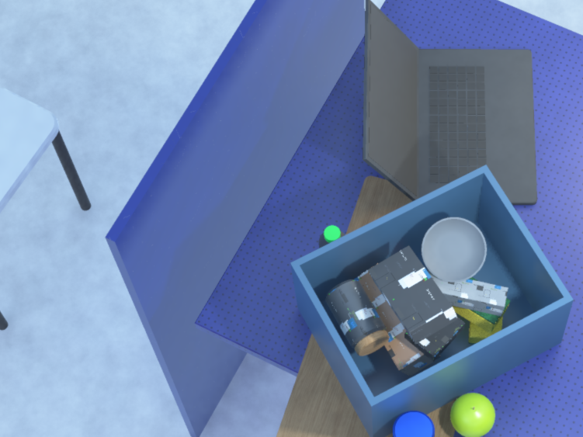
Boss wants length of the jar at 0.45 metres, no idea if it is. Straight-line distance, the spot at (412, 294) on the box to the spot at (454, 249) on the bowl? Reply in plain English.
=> About 0.16 metres.
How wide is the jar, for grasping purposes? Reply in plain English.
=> Approximately 0.07 metres.
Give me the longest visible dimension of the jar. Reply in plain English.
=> It's 0.14 metres long.
